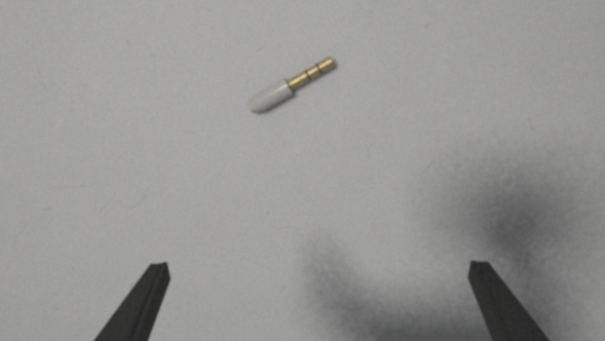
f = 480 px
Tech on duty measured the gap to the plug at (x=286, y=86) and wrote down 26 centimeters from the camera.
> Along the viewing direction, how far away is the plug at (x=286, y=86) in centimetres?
26
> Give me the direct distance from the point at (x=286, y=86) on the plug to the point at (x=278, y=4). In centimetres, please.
4
